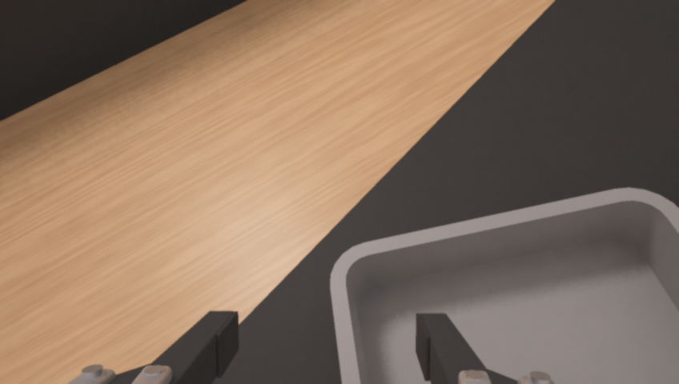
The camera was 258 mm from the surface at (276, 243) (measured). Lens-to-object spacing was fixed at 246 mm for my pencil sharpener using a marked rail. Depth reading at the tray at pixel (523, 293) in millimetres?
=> 208
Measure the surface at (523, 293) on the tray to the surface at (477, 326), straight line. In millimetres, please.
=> 27
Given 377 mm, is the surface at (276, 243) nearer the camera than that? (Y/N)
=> Y
